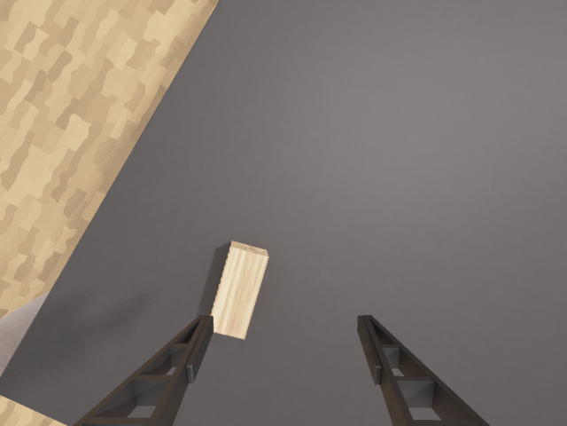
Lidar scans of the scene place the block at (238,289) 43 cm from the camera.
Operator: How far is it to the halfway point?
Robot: 21.5 cm
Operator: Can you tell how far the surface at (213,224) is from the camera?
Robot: 46.5 cm
